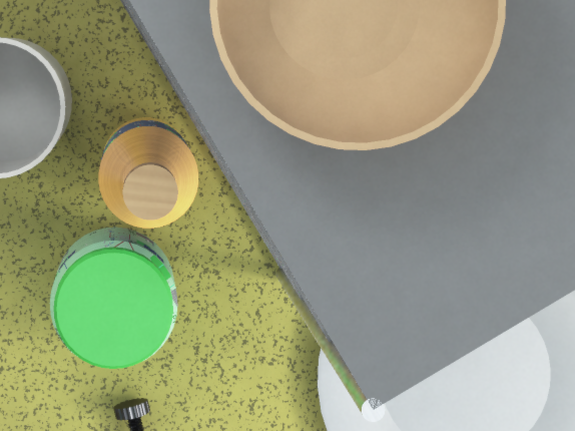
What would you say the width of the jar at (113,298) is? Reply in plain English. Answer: Roughly 7.9 cm.
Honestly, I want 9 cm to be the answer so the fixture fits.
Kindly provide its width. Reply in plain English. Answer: Probably around 7.9 cm.
